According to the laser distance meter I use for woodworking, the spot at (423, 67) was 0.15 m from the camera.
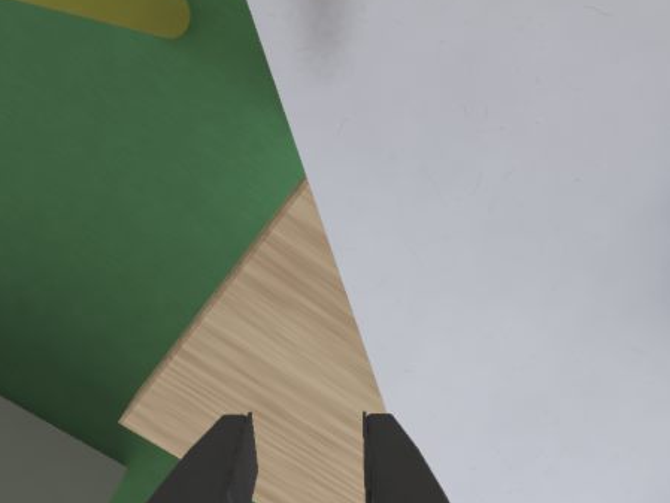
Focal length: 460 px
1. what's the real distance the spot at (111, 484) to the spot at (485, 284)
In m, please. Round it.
1.1 m.
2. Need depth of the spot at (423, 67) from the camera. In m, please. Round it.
0.15 m.
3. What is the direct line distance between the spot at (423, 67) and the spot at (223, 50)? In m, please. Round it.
0.68 m.
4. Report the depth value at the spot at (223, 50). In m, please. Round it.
0.74 m.
